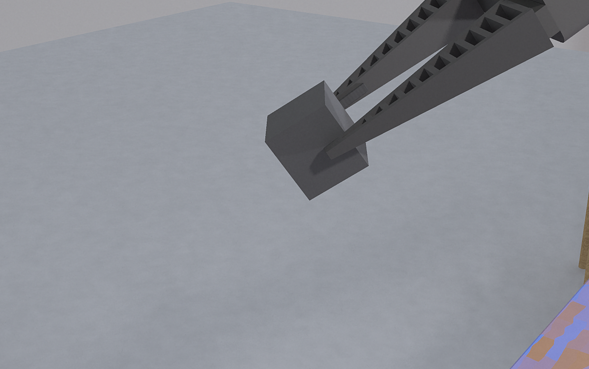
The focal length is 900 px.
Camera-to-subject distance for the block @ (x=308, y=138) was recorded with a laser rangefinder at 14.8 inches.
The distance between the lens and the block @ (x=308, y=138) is 14.8 inches.
